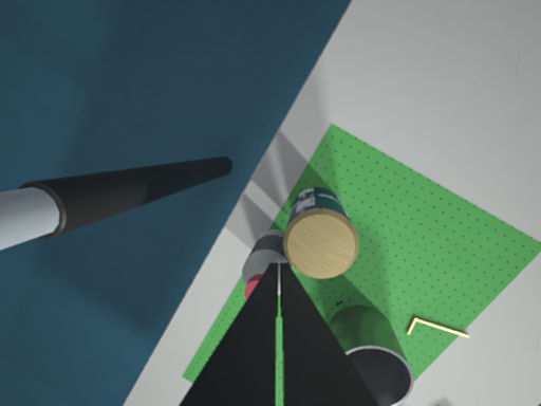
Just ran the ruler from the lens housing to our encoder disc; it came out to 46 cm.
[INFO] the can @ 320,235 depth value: 21.8 cm
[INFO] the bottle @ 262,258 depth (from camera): 27 cm
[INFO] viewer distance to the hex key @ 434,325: 34.4 cm
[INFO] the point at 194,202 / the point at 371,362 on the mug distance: 106.9 cm
